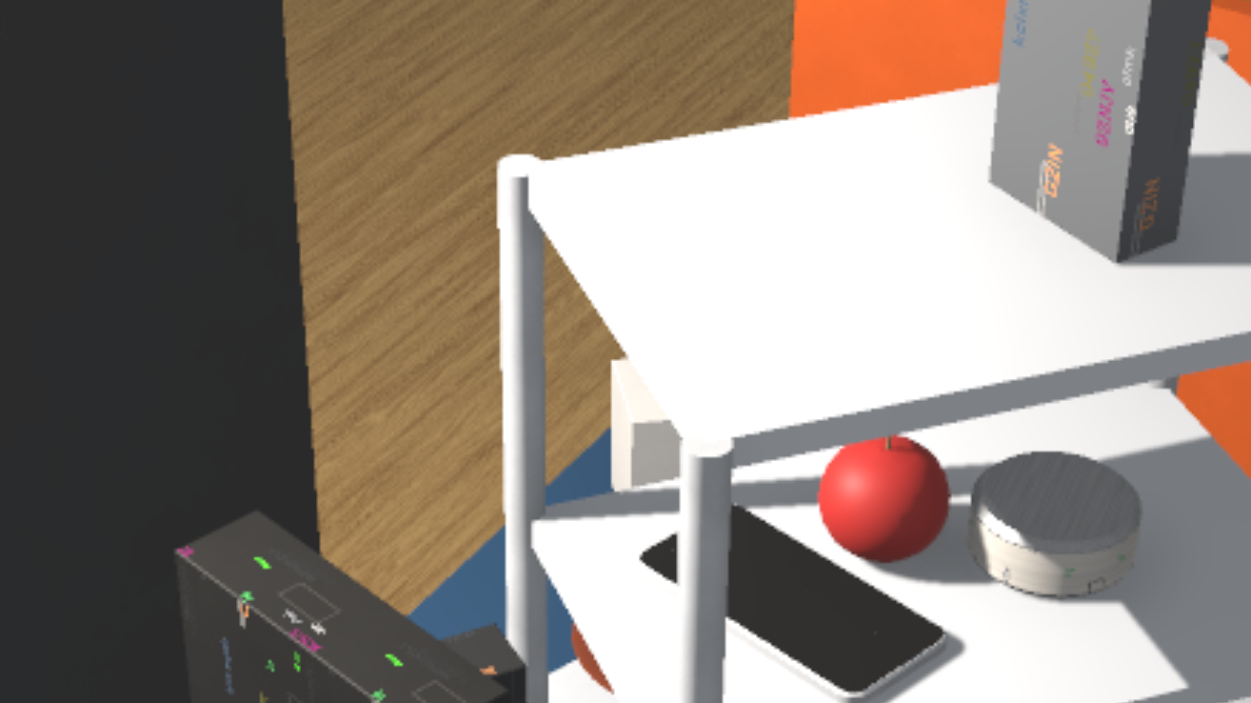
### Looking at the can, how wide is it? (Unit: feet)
0.3 ft.

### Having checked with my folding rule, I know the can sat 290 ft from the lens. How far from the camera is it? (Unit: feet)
That 290 ft doesn't fit this picture. I'd estimate 4.7 ft.

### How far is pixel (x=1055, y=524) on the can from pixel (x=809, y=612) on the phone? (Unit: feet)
0.4 ft.

